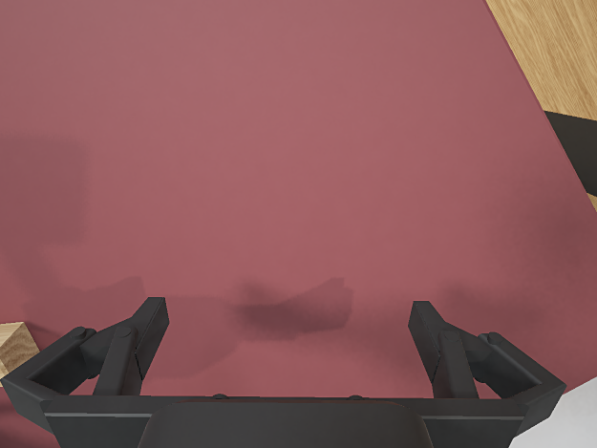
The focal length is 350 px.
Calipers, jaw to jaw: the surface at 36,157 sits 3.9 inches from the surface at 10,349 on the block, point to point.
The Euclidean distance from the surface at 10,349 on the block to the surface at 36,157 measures 3.9 inches.
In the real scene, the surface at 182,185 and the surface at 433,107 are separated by 4.5 inches, point to point.
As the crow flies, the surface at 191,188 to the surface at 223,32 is 2.6 inches.
